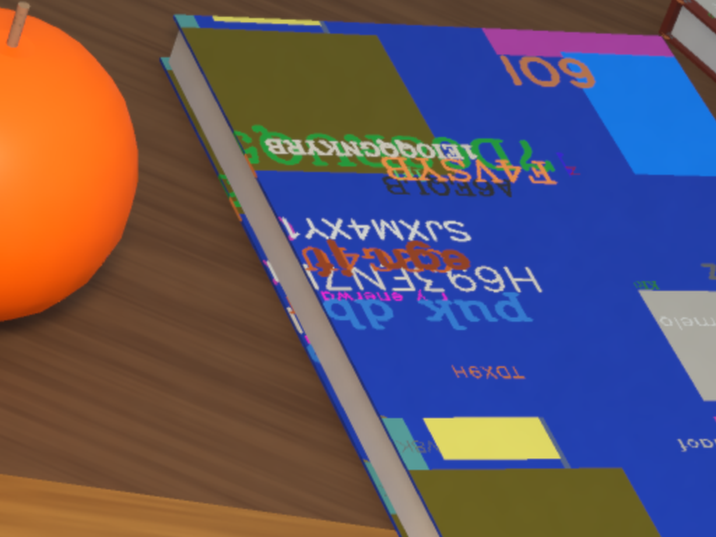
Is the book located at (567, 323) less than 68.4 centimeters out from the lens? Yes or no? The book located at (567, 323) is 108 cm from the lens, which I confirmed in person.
no

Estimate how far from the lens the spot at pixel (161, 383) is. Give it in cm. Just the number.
103.8

